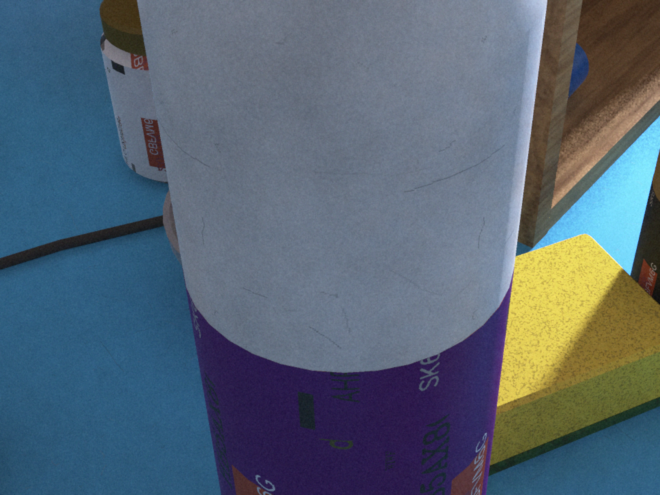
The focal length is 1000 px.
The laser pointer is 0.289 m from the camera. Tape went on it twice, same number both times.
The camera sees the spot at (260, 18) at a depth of 0.183 m.
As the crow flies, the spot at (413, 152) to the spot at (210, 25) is 0.046 m.
